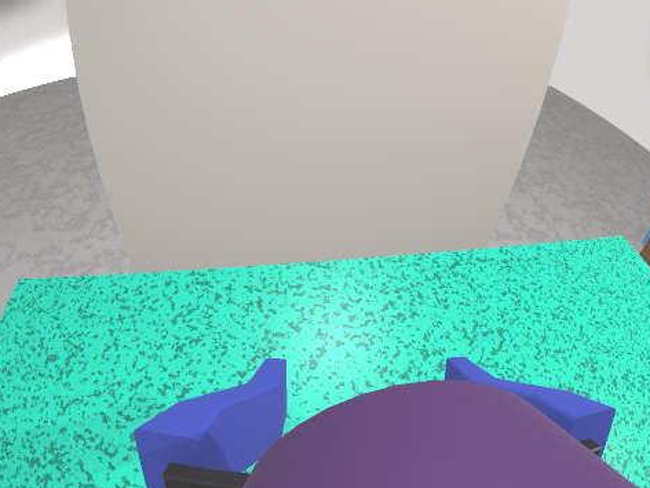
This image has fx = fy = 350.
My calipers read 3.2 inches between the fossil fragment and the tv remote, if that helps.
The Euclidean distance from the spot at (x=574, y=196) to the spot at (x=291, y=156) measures 79.5 inches.
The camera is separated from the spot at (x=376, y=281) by 10.1 inches.
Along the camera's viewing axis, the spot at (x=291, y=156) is 18.5 inches out.
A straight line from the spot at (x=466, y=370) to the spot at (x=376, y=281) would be 5.6 inches long.
